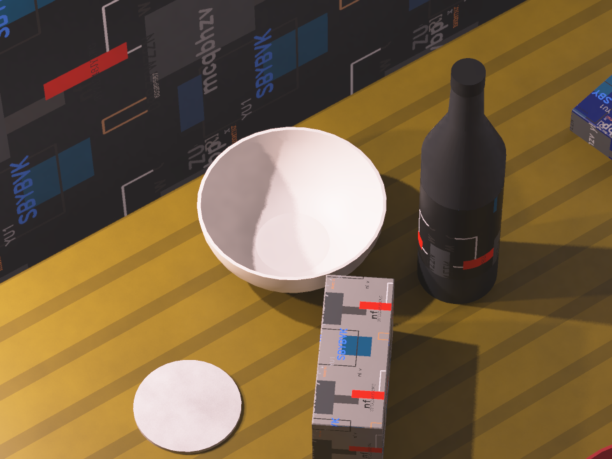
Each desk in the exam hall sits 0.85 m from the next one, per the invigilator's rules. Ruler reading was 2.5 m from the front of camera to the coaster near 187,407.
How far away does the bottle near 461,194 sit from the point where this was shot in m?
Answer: 2.4 m
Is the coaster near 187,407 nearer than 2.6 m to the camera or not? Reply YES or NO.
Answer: YES
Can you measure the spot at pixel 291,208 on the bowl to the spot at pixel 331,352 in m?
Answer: 0.2 m
